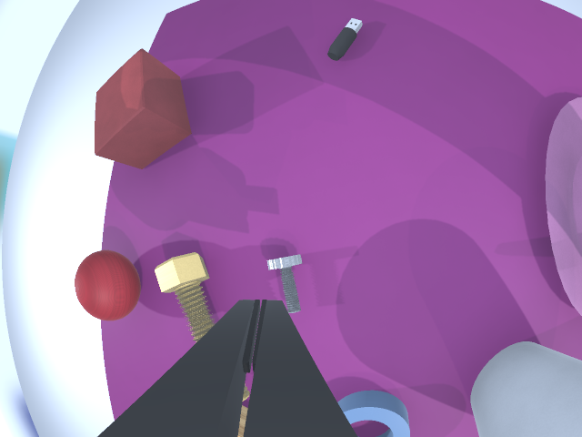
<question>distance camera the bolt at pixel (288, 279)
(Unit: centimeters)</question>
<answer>around 14.3 cm</answer>
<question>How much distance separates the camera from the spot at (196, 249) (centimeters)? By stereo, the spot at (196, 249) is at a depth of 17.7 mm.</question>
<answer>It looks closer to 17.7 cm, so I'd double-check that 17.7 mm.</answer>
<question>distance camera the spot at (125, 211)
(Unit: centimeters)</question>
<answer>around 20.7 cm</answer>
